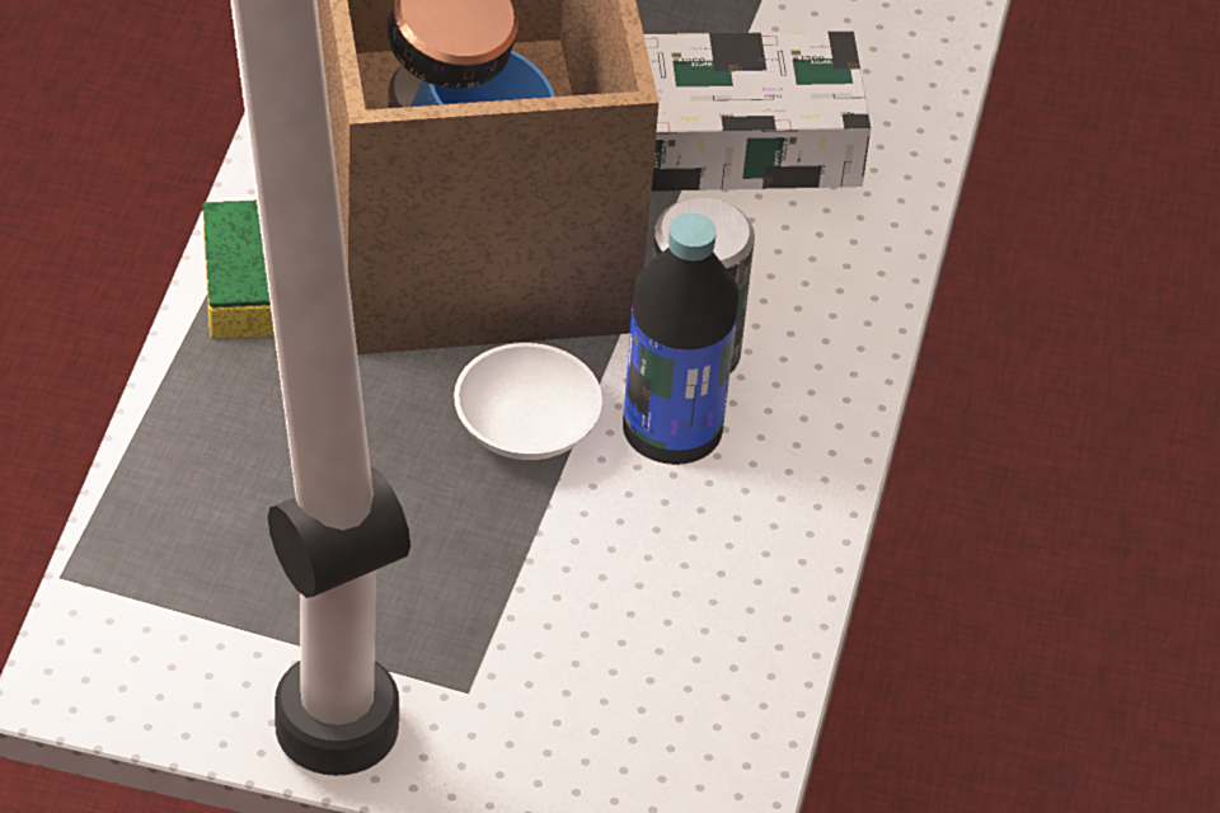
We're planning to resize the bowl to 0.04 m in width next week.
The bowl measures 0.1 m across.
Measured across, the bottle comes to 0.07 m.
